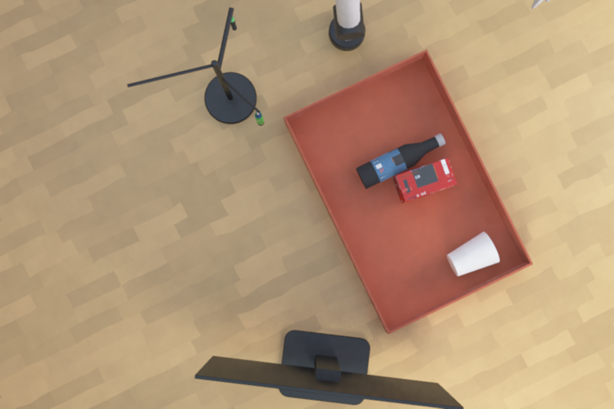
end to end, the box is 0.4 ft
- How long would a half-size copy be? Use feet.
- That would be 0.2 ft.
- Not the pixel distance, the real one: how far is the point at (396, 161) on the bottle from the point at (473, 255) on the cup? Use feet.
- It comes to 0.8 ft.
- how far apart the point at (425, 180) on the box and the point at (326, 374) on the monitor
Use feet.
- It comes to 1.5 ft.
